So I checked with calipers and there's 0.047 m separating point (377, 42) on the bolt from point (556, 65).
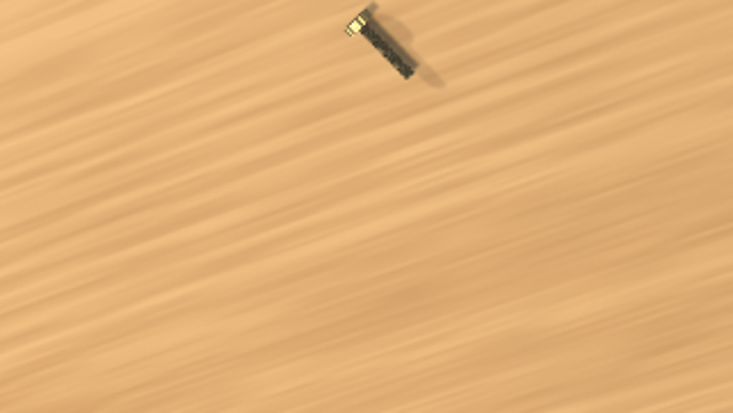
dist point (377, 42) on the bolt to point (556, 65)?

Straight line: 0.047 m.

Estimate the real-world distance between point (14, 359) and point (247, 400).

0.069 m

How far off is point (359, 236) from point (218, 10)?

0.072 m

